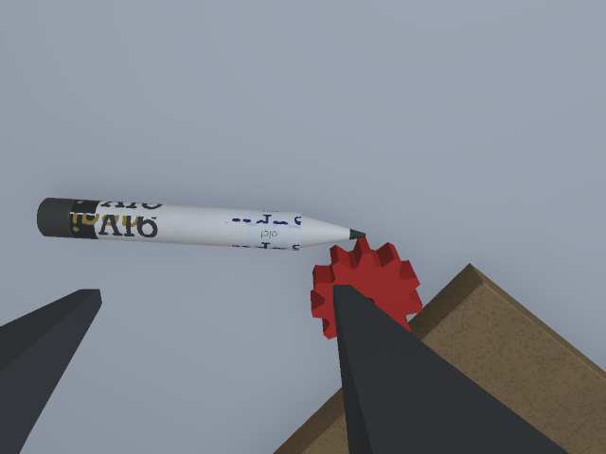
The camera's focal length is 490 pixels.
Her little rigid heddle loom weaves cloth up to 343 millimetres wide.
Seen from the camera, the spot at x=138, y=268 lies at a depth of 232 millimetres.
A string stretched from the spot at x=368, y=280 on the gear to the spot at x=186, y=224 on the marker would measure 82 millimetres.
